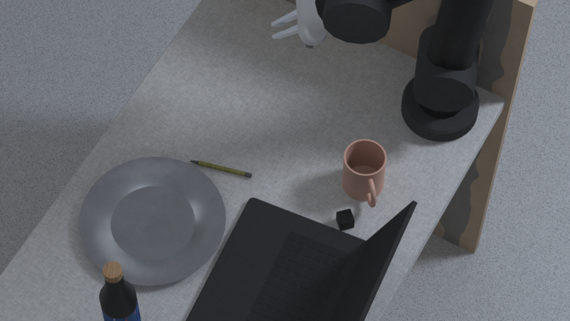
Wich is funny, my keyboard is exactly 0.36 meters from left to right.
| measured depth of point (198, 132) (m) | 2.74 |
